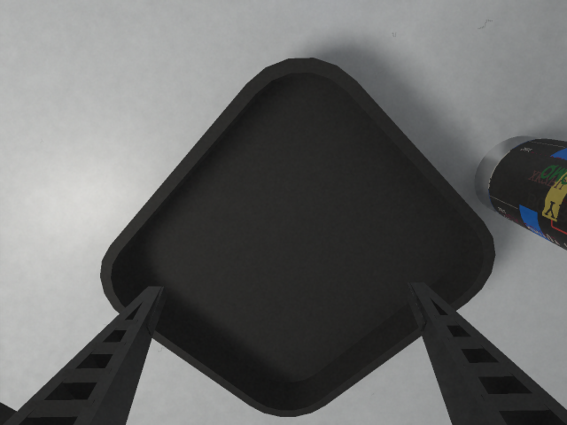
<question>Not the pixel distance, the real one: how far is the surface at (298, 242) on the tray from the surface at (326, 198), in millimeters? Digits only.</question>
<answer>35</answer>
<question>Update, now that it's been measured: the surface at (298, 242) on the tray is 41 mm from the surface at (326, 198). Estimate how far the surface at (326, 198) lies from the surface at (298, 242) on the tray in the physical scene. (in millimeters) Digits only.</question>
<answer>41</answer>
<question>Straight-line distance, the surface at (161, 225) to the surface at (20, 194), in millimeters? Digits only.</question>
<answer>109</answer>
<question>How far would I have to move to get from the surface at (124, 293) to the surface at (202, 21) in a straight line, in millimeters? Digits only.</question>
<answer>200</answer>
